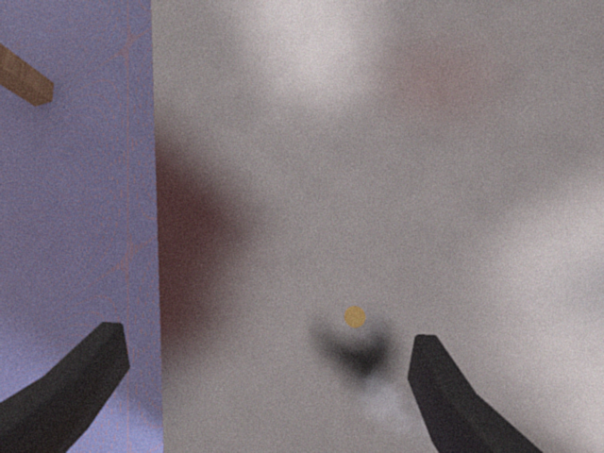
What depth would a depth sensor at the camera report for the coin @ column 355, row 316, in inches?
14
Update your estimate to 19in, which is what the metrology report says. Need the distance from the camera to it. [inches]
19
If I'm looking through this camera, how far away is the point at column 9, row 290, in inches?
71
